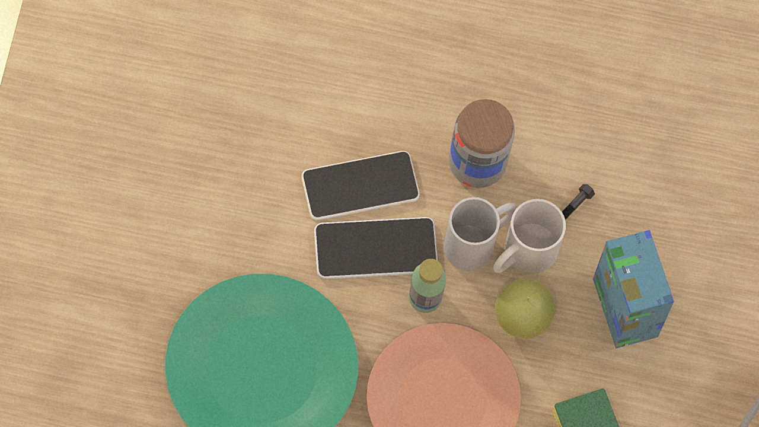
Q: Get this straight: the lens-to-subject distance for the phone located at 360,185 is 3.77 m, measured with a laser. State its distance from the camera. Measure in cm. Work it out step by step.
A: Depth = 377.0 cm (as stated)
There's nothing to calculate: the depth is 377.0 cm.
